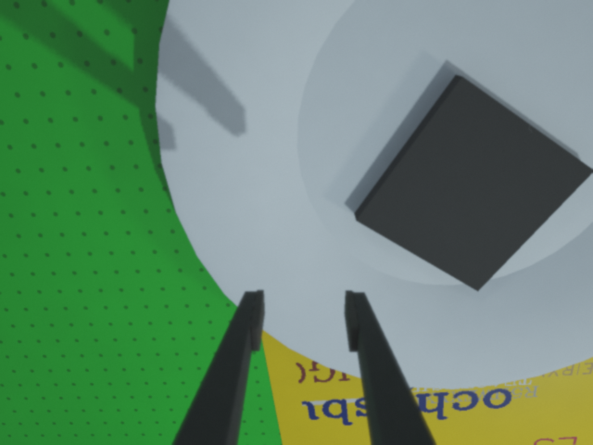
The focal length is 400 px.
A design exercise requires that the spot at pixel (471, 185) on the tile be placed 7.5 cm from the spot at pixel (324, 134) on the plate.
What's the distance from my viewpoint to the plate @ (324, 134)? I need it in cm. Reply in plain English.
Along the camera's viewing axis, the plate @ (324, 134) is 15.6 cm out.

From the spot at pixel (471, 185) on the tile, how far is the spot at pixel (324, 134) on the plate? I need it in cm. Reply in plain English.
A string stretched from the spot at pixel (471, 185) on the tile to the spot at pixel (324, 134) on the plate would measure 6 cm.

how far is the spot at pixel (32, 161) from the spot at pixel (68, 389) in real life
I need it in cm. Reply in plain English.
A string stretched from the spot at pixel (68, 389) to the spot at pixel (32, 161) would measure 13.1 cm.

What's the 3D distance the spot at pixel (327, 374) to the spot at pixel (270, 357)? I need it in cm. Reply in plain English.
From the spot at pixel (327, 374) to the spot at pixel (270, 357) it is 3.2 cm.

